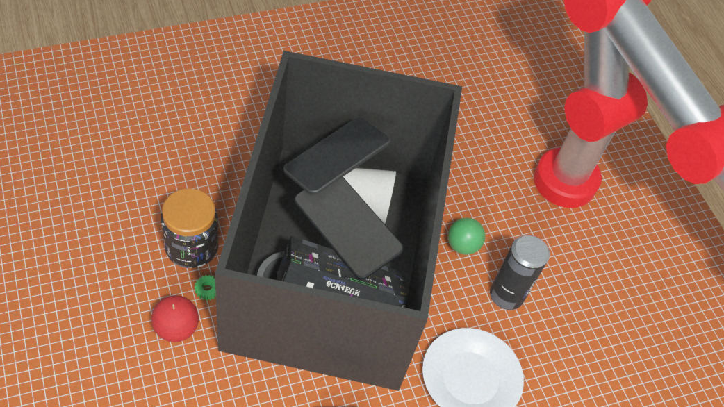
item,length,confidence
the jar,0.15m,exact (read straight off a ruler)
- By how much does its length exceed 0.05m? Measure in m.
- 0.1m
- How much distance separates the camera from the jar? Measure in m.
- 1.56m
